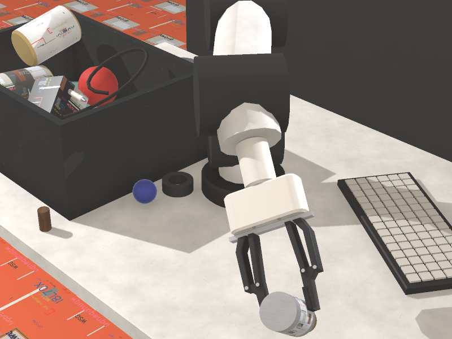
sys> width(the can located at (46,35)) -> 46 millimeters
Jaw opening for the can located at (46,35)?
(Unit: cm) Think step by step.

Real size = 4.6 cm (as stated)
There's nothing to calculate: the width is 4.6 cm.
